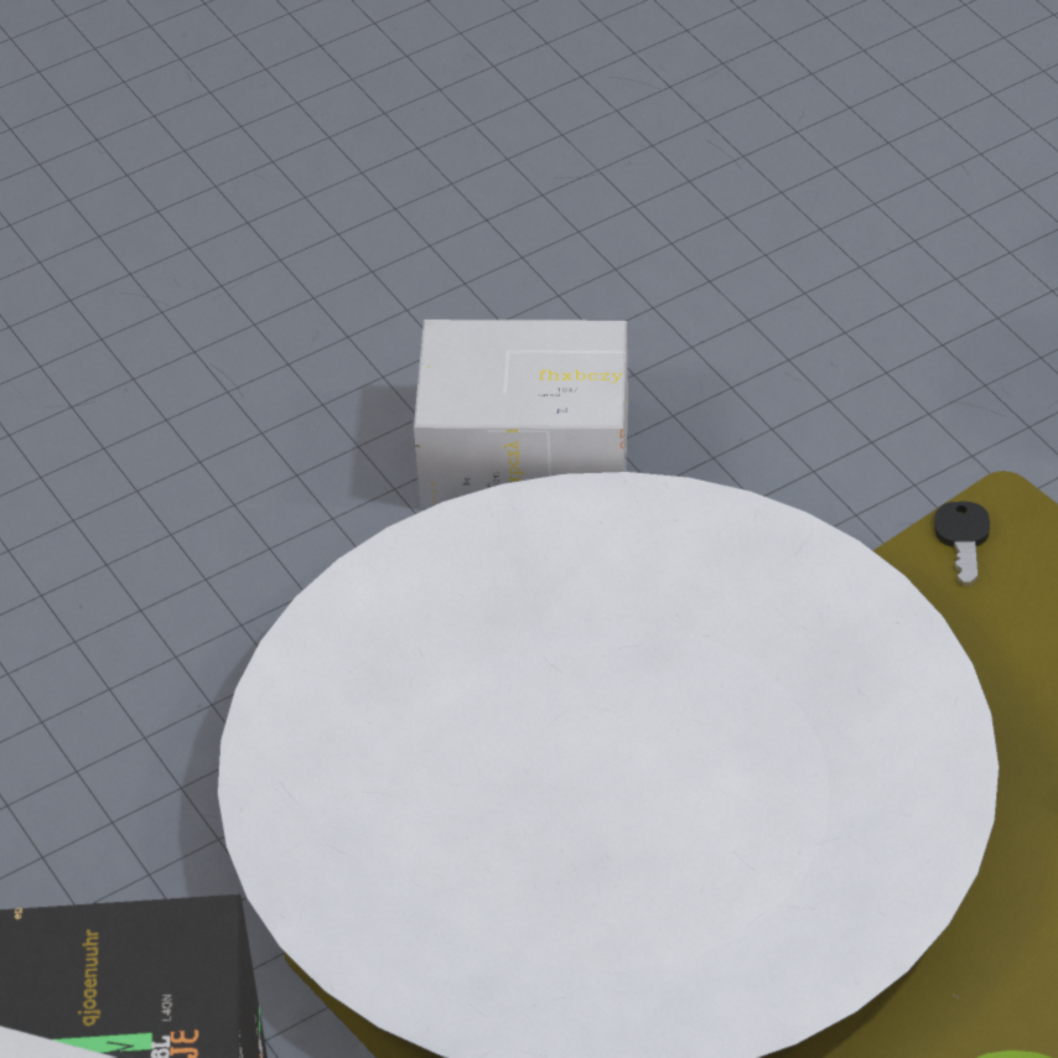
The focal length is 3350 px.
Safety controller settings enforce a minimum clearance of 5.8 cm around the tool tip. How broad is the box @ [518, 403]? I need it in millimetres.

75

